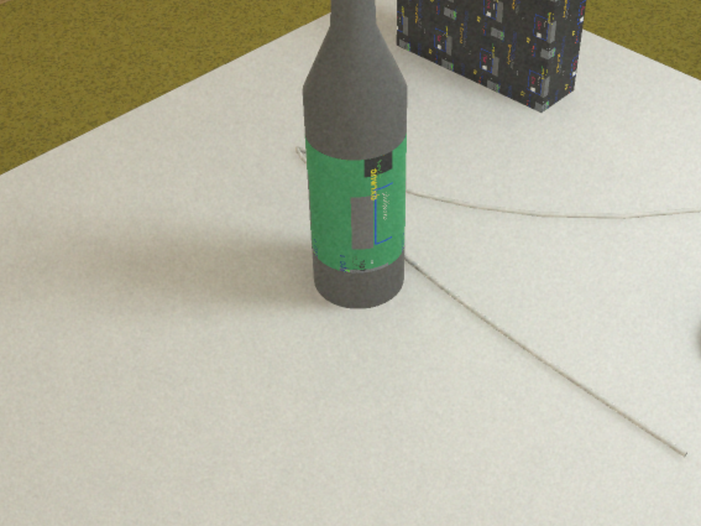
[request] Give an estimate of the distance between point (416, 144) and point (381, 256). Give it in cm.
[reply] Estimated: 23.1 centimetres.
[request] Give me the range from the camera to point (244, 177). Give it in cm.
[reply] About 100.7 centimetres from the camera.
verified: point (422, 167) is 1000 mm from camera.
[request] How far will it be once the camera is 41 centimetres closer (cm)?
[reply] It works out to 59 centimetres.
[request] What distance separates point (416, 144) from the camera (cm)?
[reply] 102.8 centimetres.
